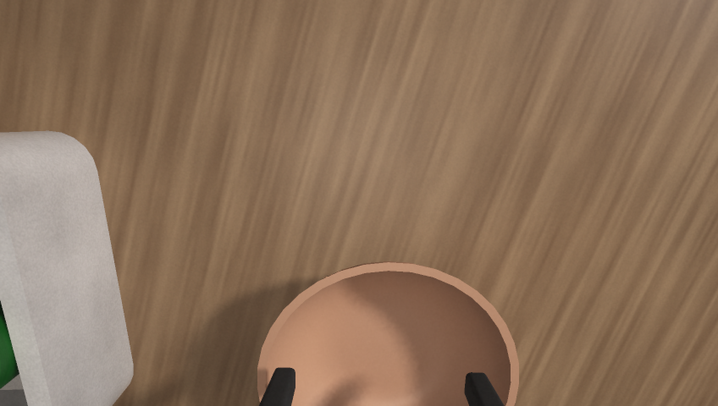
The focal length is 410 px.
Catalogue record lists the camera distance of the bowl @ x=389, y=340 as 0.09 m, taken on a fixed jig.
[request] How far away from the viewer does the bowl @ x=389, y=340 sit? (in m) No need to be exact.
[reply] The bowl @ x=389, y=340 has a depth from the camera of 0.09 m.
